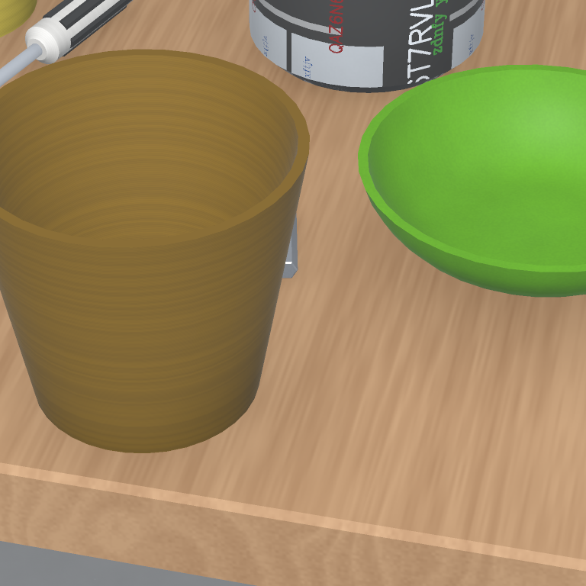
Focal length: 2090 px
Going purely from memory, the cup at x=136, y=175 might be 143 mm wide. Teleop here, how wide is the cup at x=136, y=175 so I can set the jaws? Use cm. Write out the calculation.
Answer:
Depth ≈ 53.6 cm
Edge pixels: (1, 294), (300, 194)
Span in the image = √((300 - 1)² + (294 - 194)²) = 315 px
Actual span = depth · span in the image / focal length = 53.6 · 315 / 2090 = 8.1 cm
